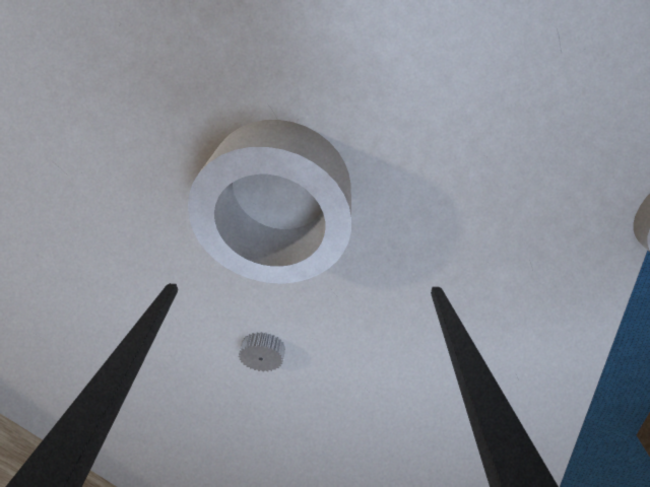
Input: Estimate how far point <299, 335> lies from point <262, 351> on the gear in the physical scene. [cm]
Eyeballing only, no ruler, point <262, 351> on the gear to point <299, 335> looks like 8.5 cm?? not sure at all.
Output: 4.3cm
